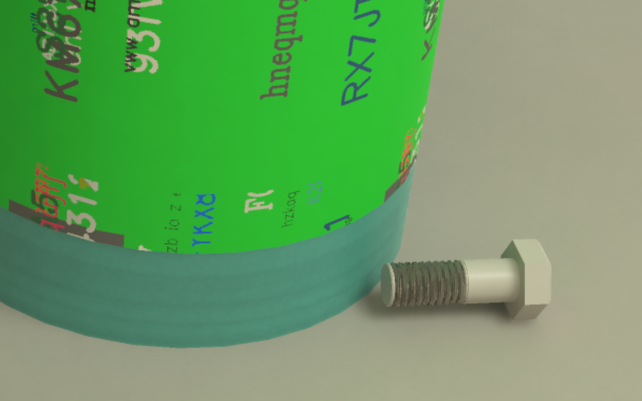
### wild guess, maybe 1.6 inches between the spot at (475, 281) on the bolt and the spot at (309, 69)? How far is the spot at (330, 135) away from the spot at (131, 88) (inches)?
1

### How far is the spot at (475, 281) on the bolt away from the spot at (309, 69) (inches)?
1.7

